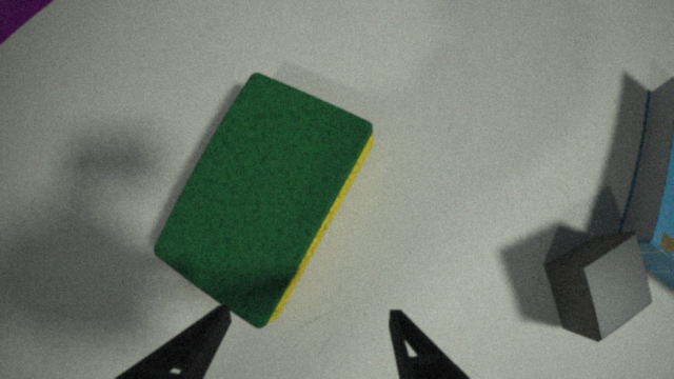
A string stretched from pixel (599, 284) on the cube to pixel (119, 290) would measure 26.2 cm.
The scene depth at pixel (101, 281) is 18.3 cm.
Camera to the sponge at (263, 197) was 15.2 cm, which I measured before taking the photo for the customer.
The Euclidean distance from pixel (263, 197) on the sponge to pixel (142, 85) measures 13.8 cm.
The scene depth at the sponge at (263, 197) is 15.2 cm.
